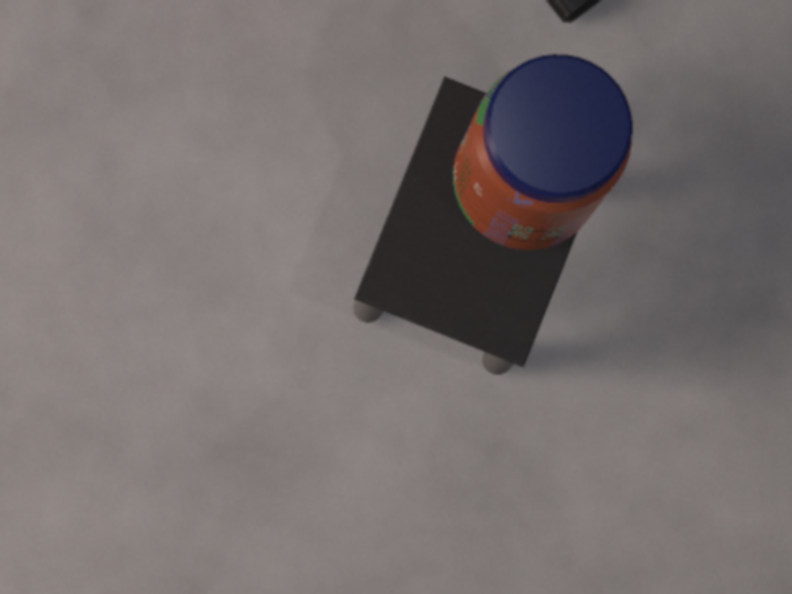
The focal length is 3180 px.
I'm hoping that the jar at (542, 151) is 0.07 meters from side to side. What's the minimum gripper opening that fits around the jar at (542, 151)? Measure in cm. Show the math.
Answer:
Distance from the camera ≈ 132.0 cm
Endpoints: (474, 117), (613, 187)
Apparent size = √((613 − 474)² + (187 − 117)²) = 156 px
Actual size = distance from the camera × apparent size / focal length = 132.0 × 156 / 3180 = 6.5 cm
